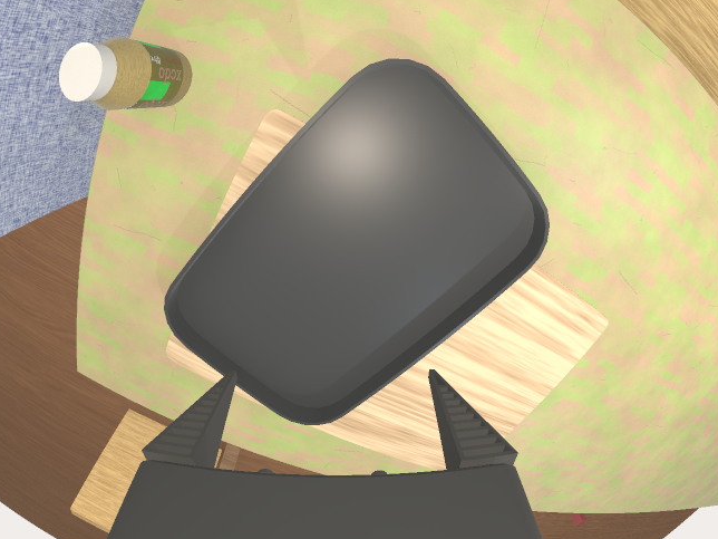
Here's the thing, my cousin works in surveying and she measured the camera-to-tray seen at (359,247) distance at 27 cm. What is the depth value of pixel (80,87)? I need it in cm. 13.6
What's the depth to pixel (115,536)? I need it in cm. 7
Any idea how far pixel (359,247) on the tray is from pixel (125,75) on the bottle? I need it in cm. 18.8
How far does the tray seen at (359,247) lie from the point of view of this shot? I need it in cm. 27
